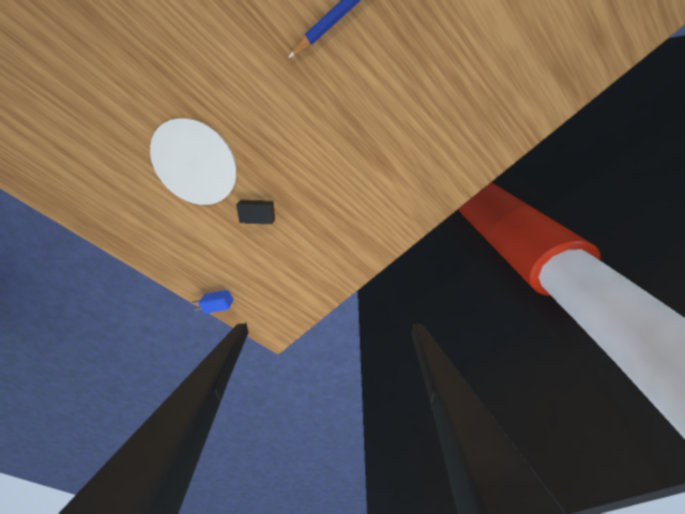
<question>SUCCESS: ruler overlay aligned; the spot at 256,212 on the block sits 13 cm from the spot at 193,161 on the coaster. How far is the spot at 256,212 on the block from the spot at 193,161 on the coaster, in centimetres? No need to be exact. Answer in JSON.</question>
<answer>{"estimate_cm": 13}</answer>
